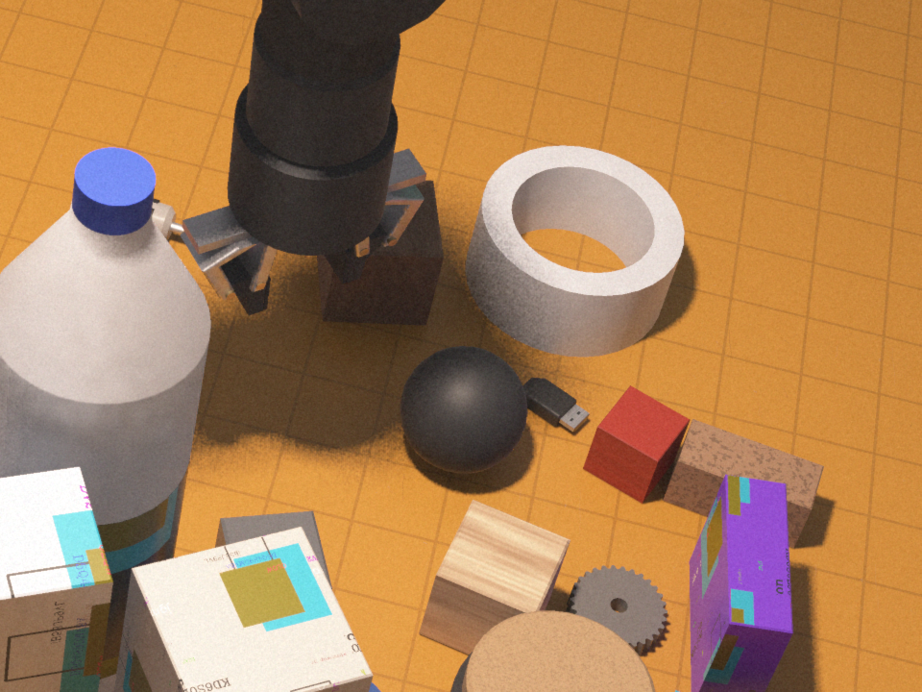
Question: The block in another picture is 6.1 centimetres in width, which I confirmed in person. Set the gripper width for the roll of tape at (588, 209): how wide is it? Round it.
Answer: The roll of tape at (588, 209): about 10 centimetres.

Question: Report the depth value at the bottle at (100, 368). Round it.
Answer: Roughly 98 centimetres.

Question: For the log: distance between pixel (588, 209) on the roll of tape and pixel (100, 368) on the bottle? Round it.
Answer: About 48 centimetres.

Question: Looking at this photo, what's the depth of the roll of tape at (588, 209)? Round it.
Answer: The camera is 140 centimetres from the roll of tape at (588, 209).

